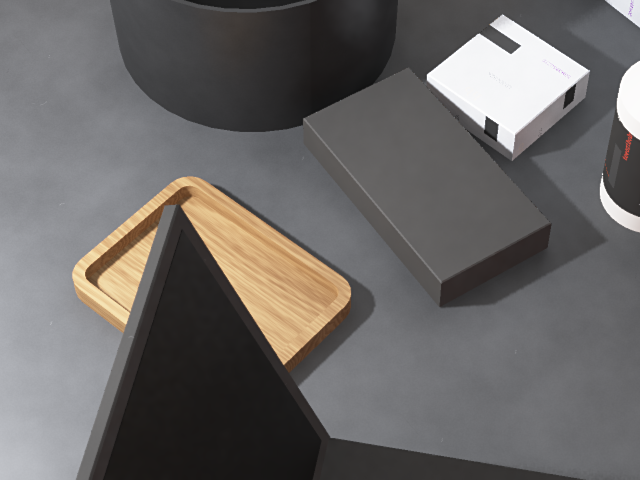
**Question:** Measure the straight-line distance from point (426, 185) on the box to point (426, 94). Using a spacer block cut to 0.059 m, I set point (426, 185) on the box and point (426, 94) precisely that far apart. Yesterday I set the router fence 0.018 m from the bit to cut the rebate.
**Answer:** 0.059 m

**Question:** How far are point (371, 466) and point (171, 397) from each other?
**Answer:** 0.149 m

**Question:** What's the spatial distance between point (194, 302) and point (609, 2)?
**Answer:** 0.379 m

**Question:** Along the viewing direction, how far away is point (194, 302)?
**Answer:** 0.615 m

